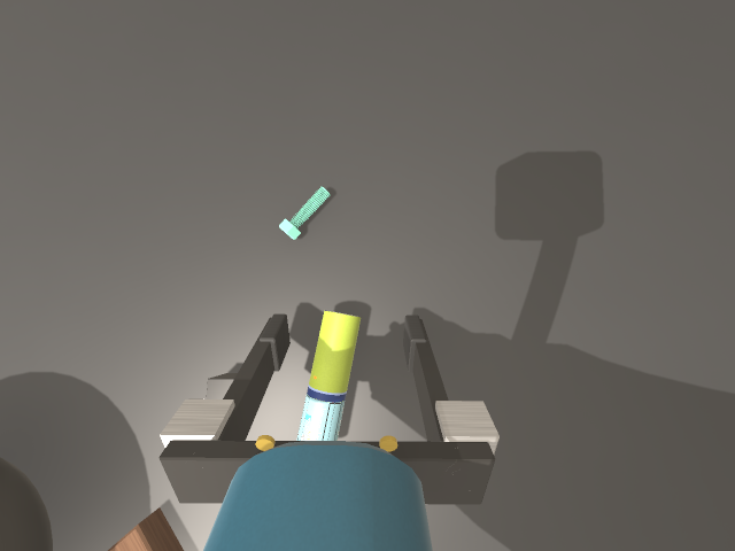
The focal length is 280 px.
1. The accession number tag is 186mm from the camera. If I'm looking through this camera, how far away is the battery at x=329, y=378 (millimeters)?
Around 141mm
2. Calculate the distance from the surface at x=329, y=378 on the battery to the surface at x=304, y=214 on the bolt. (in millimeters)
Around 97mm
